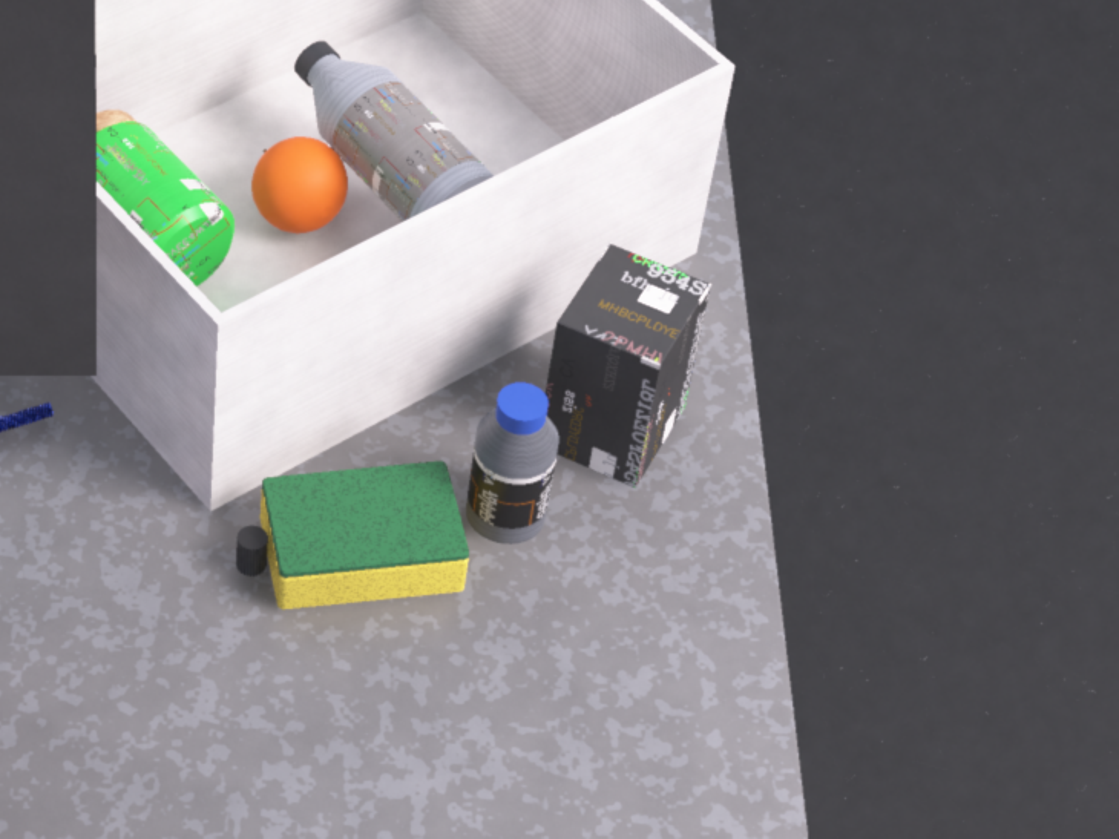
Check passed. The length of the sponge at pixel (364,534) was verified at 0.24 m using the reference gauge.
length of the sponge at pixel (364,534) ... 0.24 m
